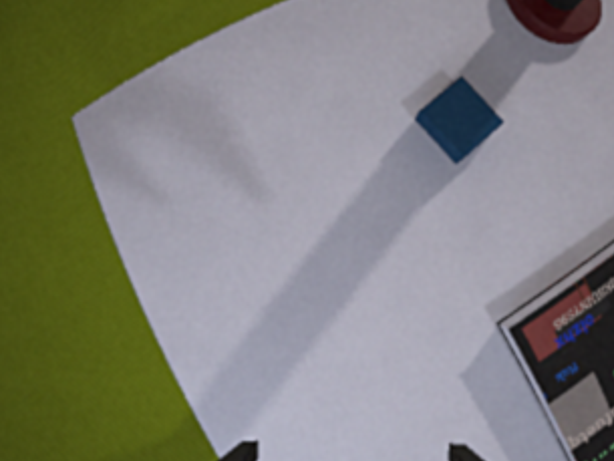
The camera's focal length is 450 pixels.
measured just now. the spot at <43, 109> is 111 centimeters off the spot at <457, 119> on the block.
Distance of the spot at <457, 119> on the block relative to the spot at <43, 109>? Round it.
111 centimeters, as you mentioned.
